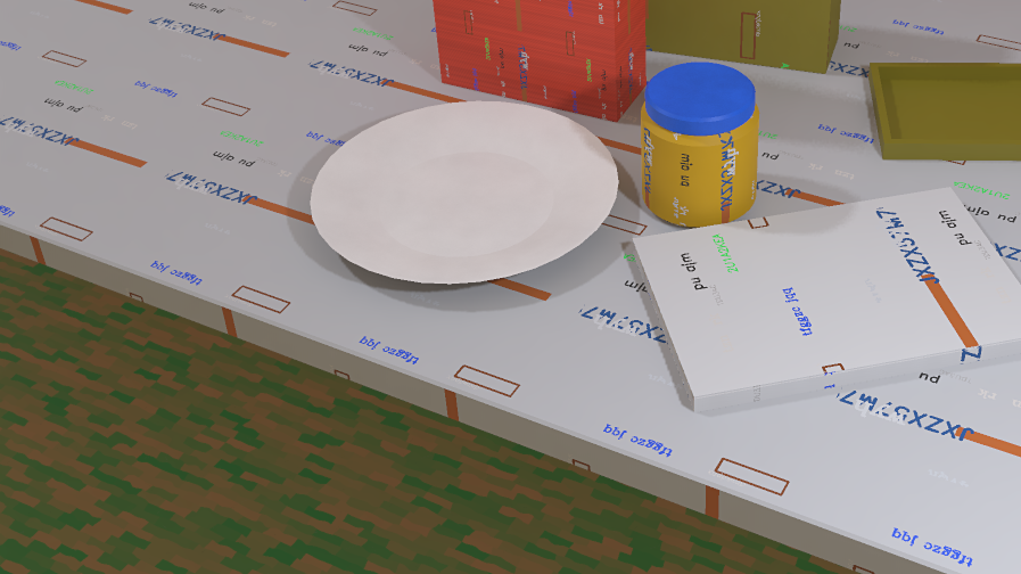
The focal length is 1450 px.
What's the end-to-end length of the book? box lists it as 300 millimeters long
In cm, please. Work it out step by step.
True size ≈ 30.0 cm (as stated)
Answer: 30.0 cm
